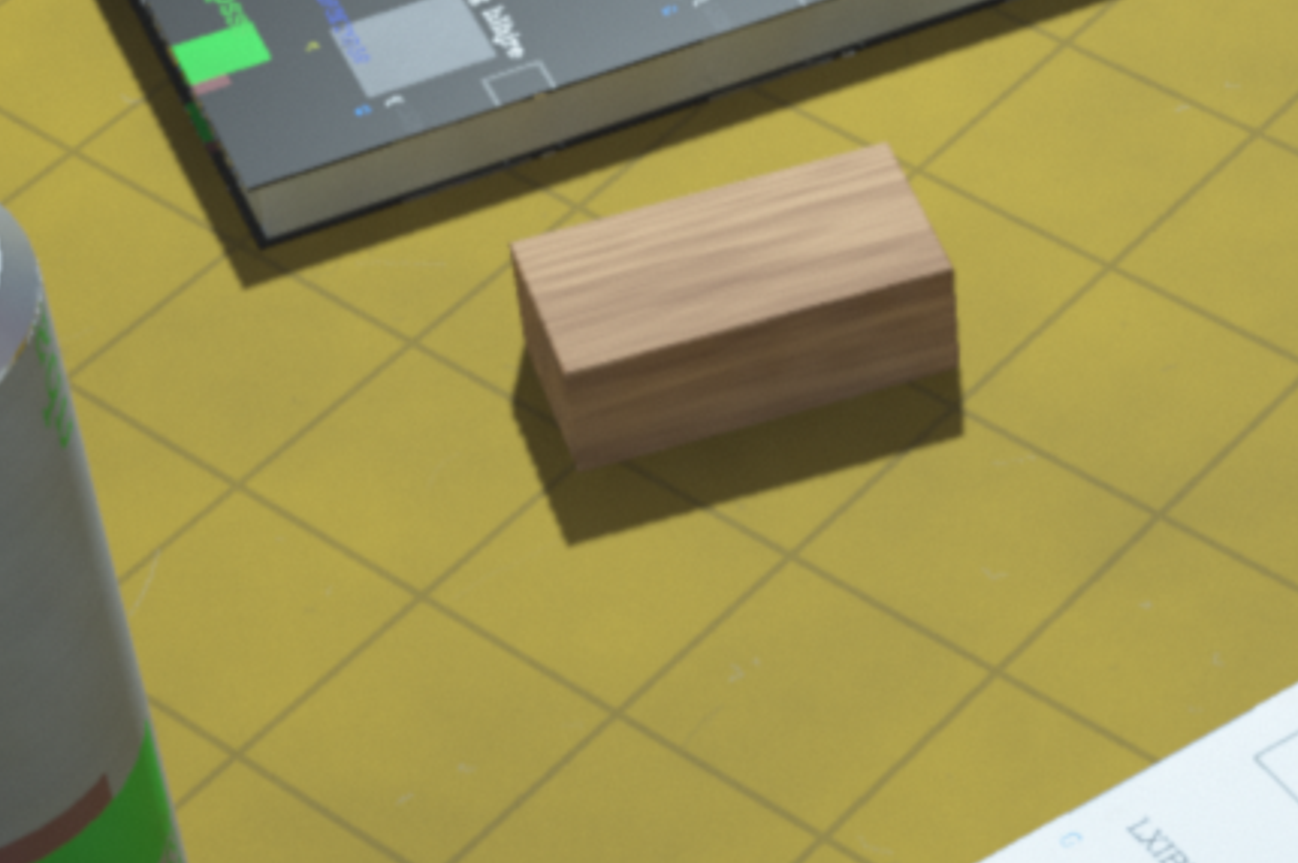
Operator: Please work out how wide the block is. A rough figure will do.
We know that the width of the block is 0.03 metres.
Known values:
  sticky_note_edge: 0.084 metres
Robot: 0.03 metres
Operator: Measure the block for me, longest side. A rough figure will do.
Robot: 0.05 metres
